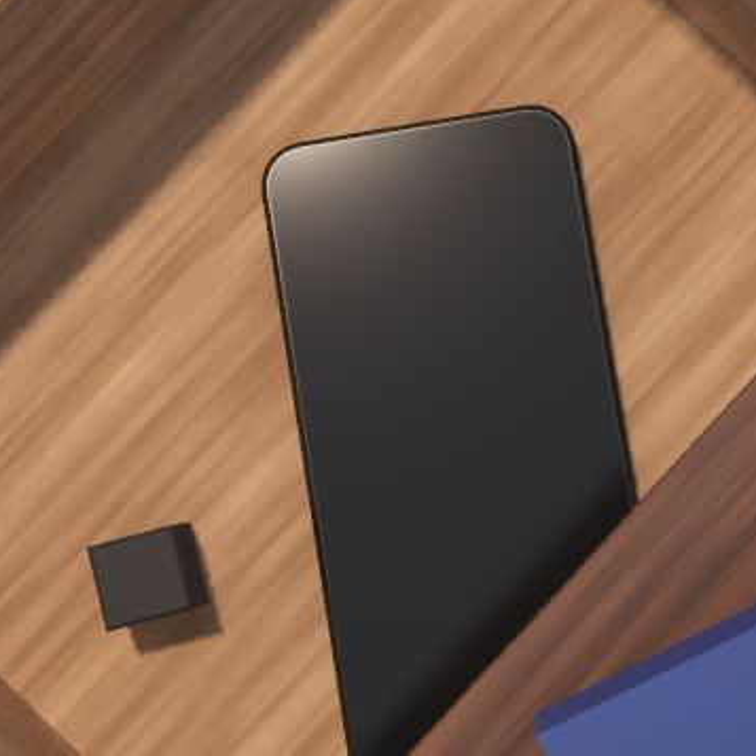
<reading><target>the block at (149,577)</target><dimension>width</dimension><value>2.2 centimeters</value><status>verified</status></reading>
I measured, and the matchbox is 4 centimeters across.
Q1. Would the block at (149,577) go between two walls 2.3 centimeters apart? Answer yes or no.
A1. Yes.

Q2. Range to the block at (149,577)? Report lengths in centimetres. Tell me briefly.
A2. The camera is 42 centimeters from the block at (149,577).

